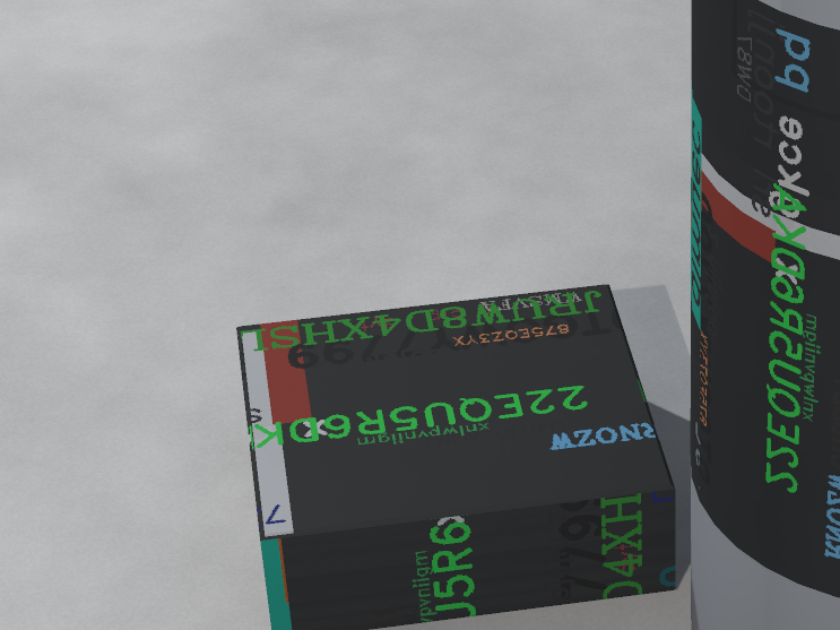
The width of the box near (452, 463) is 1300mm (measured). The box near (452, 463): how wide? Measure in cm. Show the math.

1300mm can't be right, so I'll go by the picture.
Distance from the camera ≈ 52.7 cm
Edge pixels: (254, 484), (658, 436)
Span in pixels = sqrt((658 - 254)^2 + (484 - 436)^2) = 407 px
Focal length ≈ 2590 px
Actual span = distance from the camera * span in pixels / focal length = 52.7 * 407 / 2590 = 8.3 cm
